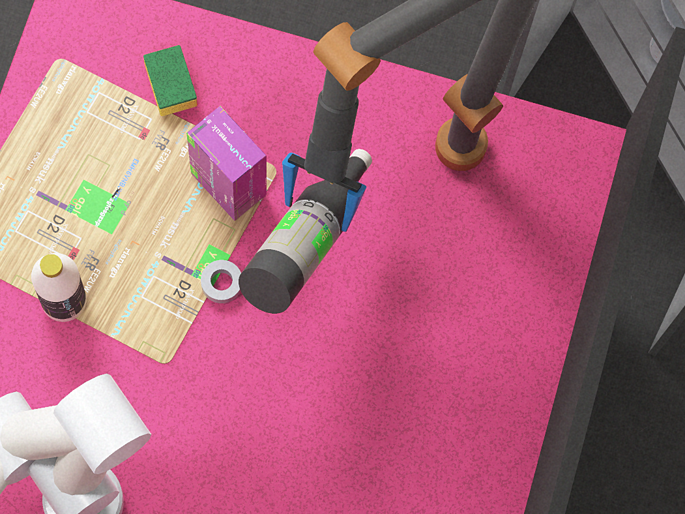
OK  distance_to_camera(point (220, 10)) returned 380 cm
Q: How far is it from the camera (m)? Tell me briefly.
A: 3.8 metres from the camera.
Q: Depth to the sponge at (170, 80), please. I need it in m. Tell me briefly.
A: Depth: 2.89 metres.
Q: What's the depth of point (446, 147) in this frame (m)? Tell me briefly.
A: 2.88 metres.
